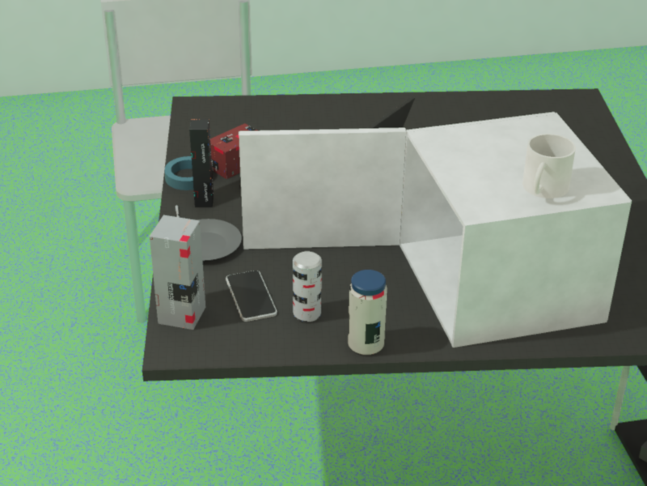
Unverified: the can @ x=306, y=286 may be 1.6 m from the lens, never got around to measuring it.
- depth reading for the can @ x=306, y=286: 2.1 m
